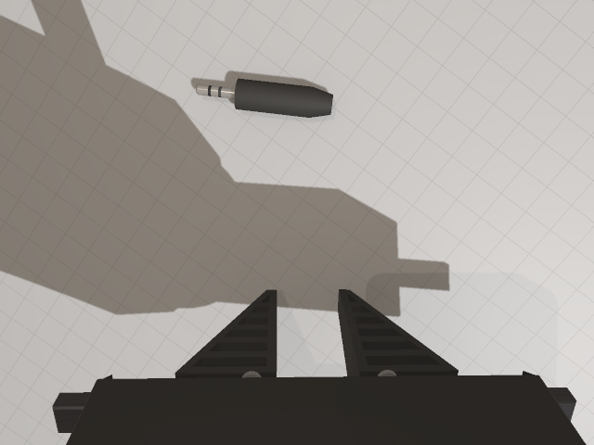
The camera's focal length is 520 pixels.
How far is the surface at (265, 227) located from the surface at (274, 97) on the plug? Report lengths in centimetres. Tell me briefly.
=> Just about 4.7 cm.
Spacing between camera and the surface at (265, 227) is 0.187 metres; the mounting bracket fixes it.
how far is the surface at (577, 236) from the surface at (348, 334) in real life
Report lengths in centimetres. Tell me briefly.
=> It comes to 8.8 cm.
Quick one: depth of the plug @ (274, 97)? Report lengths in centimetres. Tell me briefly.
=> 16.8 cm.
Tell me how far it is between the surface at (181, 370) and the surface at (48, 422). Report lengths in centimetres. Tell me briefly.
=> Straight line: 11.2 cm.
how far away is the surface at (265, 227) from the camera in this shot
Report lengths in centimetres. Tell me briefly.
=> 18.7 cm.
